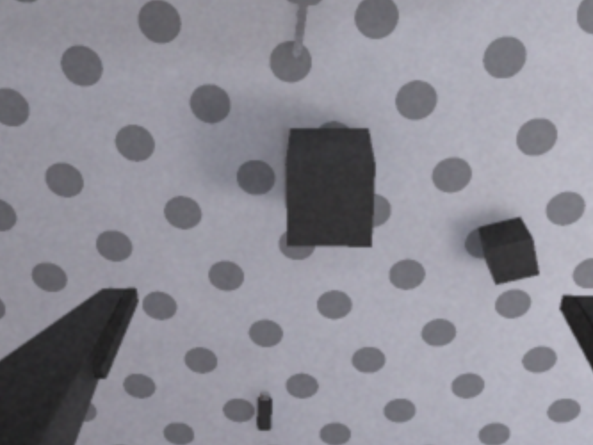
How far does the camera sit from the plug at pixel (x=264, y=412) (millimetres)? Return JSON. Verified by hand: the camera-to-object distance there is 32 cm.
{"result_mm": 320}
